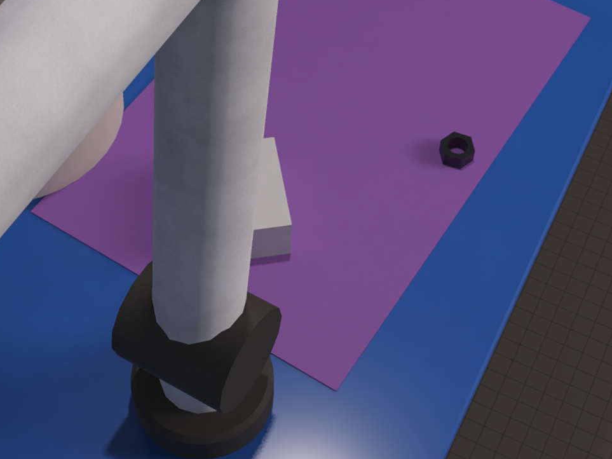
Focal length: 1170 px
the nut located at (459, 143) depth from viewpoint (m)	0.98
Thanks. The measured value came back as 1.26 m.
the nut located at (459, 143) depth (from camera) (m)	1.26
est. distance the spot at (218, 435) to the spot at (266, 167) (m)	0.29
